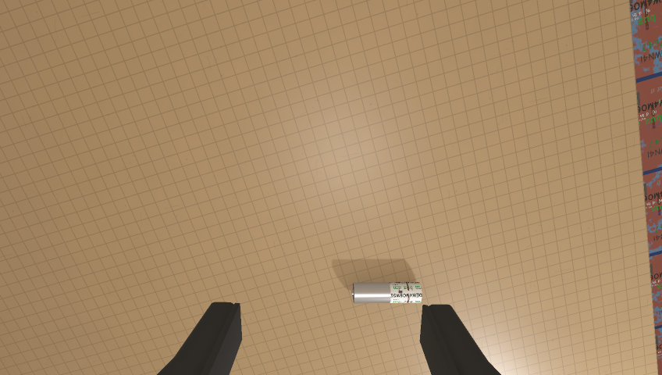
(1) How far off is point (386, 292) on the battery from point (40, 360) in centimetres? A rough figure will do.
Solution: Approx. 40 cm.
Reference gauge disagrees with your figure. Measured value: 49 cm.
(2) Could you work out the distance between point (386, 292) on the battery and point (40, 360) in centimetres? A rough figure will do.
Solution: 49 cm.
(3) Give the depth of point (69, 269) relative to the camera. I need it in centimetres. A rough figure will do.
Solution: Approx. 48 cm.
